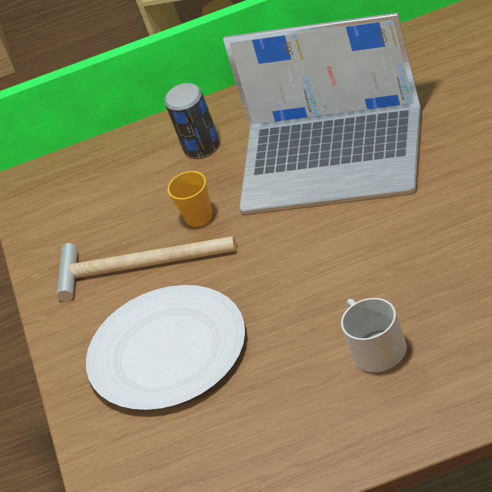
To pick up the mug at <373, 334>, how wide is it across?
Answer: For the mug at <373, 334>, the width is 0.09 m.
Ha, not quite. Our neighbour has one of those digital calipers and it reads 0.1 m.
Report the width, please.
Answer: The mug at <373, 334> measures 0.1 m across.
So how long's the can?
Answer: Along its longest axis, the can measures 0.16 m.
